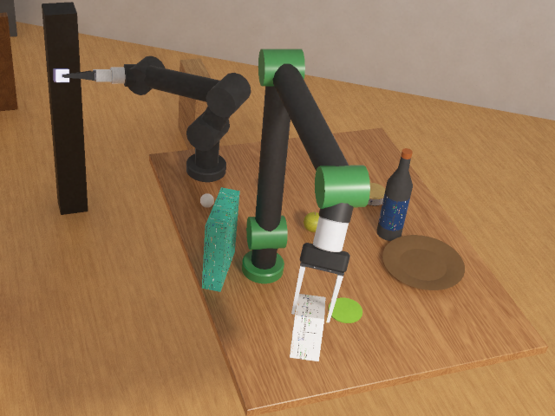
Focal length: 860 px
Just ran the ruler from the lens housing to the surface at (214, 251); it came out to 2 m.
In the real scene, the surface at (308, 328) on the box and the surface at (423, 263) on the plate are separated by 0.7 m, point to point.
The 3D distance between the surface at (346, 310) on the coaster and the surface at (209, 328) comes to 1.1 m.
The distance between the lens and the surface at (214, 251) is 2 m.
